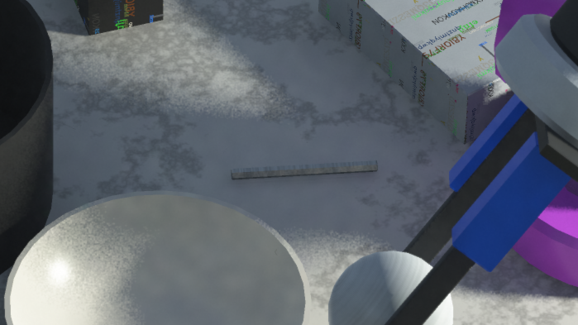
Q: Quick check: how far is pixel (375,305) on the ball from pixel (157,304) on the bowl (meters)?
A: 0.32
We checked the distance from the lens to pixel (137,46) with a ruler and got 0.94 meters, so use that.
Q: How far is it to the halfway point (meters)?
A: 0.47
